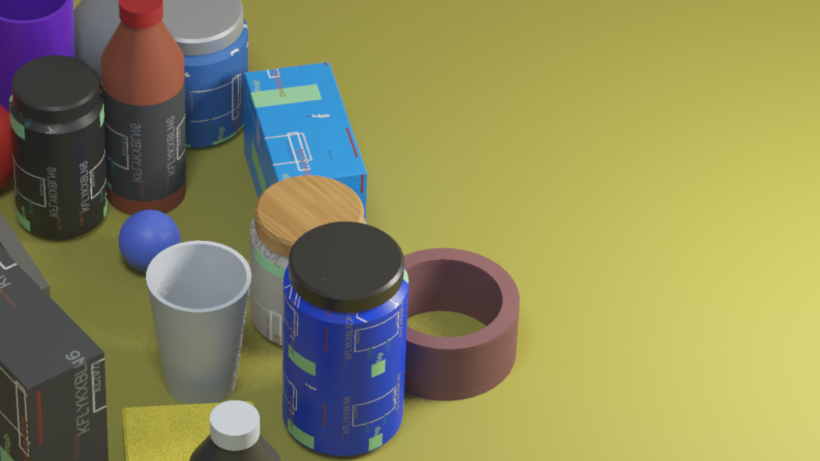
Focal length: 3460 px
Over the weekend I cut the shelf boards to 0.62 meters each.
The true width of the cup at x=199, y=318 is 0.06 meters.
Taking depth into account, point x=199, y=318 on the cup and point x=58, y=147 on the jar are 0.19 meters apart.
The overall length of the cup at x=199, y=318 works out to 0.11 meters.
